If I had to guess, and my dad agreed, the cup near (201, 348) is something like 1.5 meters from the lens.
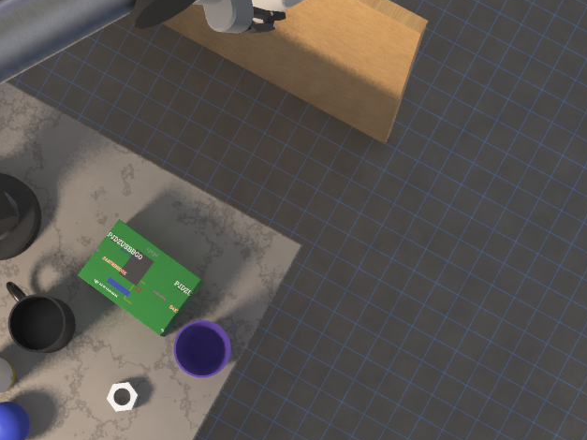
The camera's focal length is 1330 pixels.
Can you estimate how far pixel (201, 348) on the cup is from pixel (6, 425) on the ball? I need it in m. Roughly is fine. 0.3
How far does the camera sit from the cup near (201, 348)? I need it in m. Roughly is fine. 1.9
